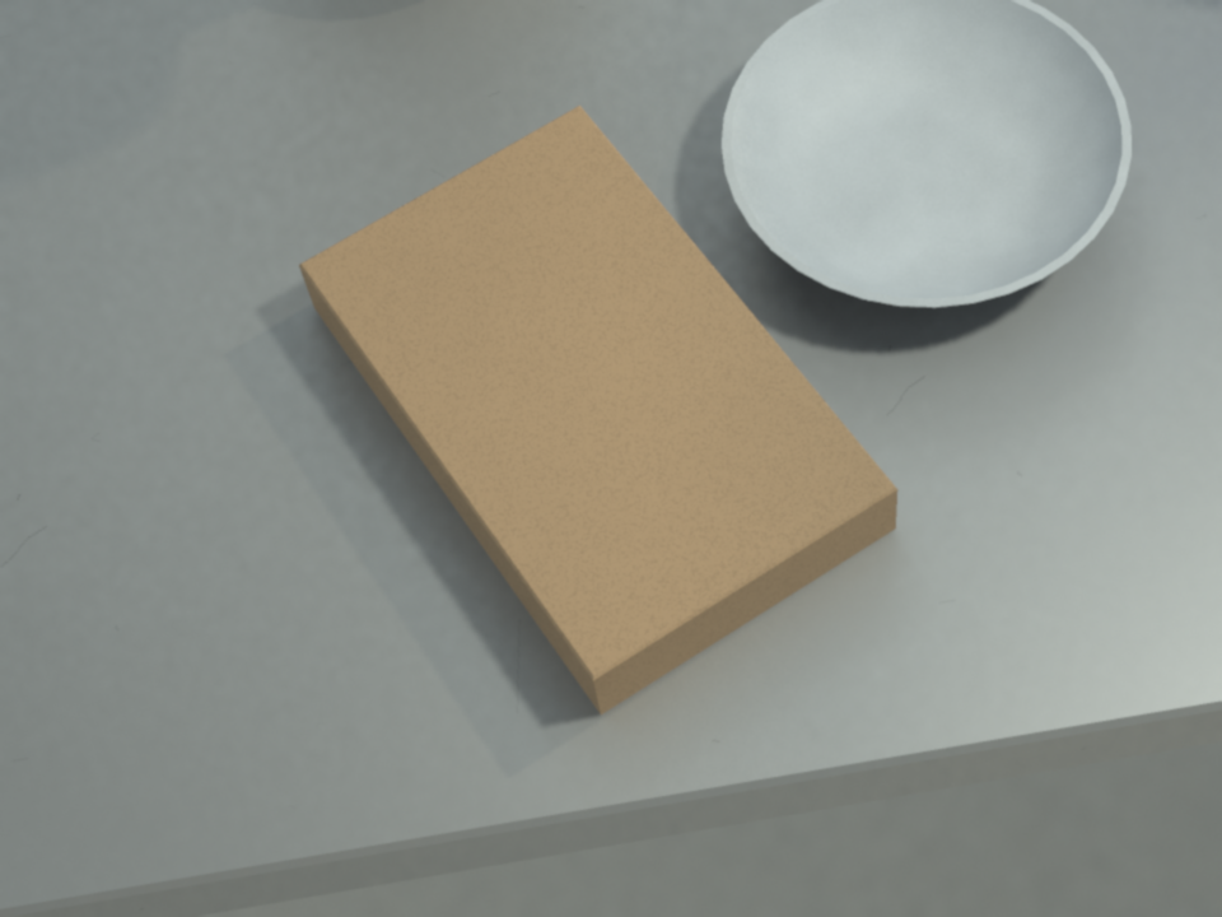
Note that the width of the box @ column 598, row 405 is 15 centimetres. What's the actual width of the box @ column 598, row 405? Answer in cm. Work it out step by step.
True size = 15.0 cm (your figure)
No estimate is needed, so the answer is 15.0 cm.
